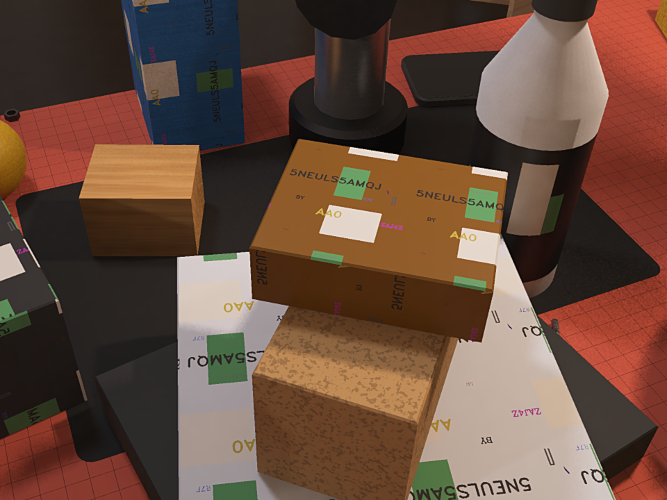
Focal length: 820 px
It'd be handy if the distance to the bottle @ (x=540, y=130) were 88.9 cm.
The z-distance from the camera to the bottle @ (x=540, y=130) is 40.8 cm.
